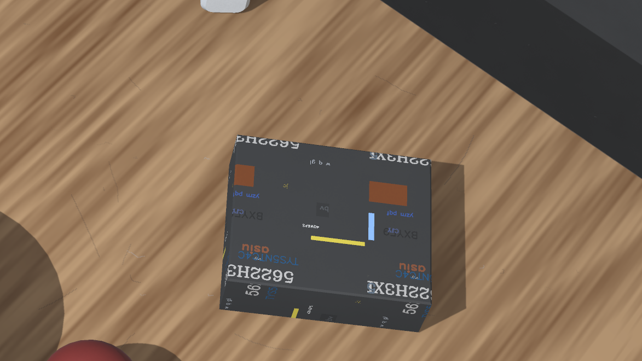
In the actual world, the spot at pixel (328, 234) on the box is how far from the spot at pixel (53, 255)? 11.9 centimeters.
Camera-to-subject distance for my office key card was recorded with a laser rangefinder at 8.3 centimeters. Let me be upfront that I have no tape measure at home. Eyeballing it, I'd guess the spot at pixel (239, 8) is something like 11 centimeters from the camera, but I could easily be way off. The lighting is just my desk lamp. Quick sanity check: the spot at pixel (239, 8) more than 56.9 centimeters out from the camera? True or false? True.
